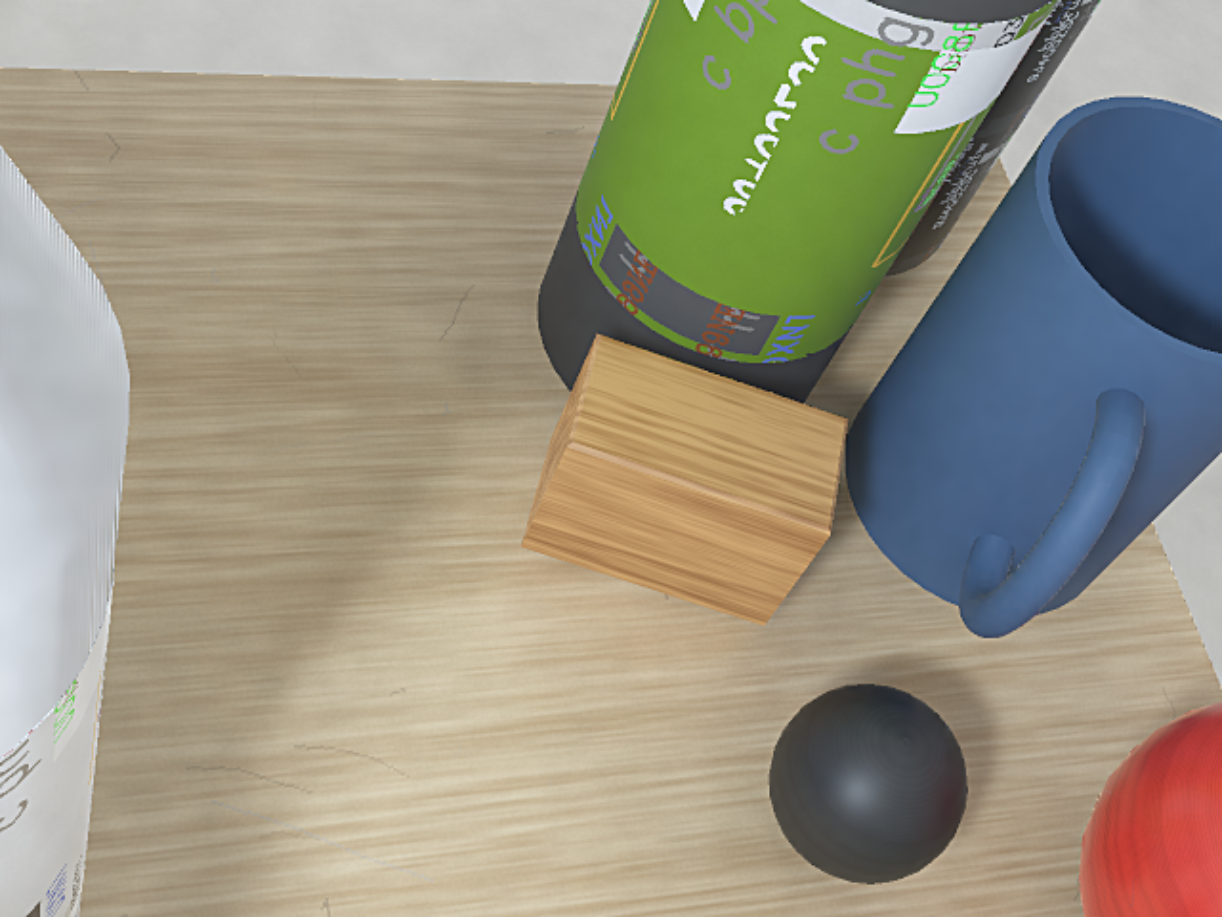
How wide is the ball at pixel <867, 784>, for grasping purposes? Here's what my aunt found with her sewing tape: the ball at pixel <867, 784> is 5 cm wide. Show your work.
True size = 5.0 cm (from the question)
No estimate is needed, so the answer is 5.0 cm.
